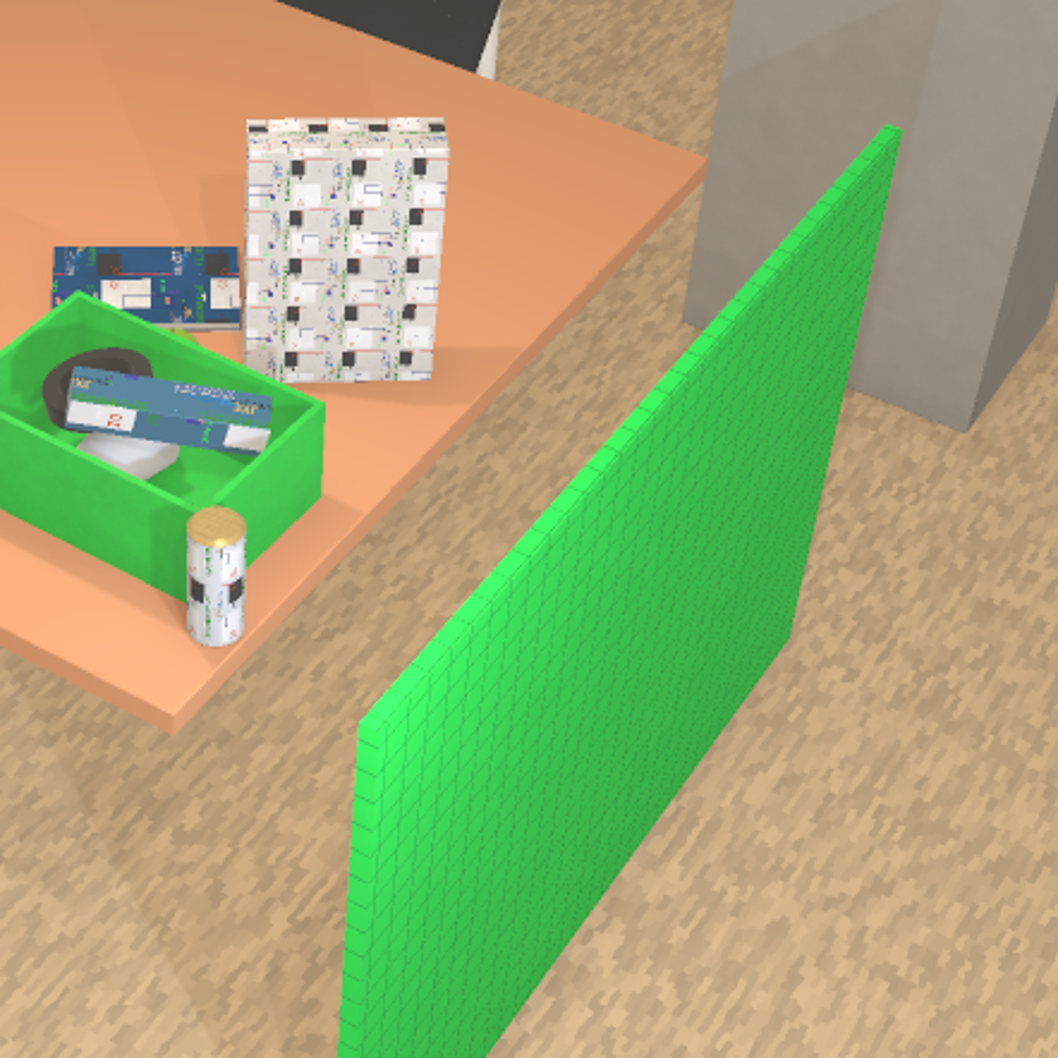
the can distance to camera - 225 cm.
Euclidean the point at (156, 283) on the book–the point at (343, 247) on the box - 29 cm.
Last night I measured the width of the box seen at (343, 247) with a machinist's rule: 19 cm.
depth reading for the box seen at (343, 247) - 245 cm.
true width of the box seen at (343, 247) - 19 cm.
